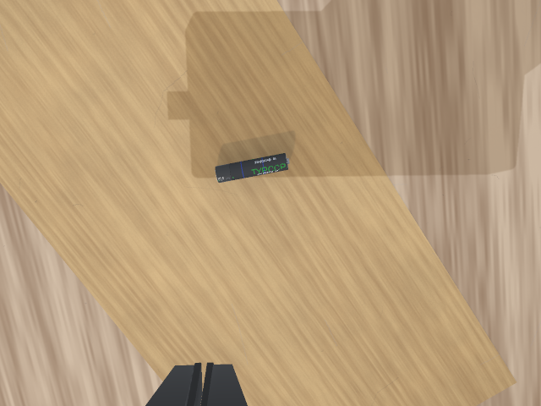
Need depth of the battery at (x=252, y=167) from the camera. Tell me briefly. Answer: The camera is 34.6 cm from the battery at (x=252, y=167).
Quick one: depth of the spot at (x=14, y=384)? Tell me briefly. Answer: About 39.2 cm.
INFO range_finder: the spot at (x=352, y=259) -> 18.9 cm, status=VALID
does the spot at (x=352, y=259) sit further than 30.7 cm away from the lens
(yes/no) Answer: No.
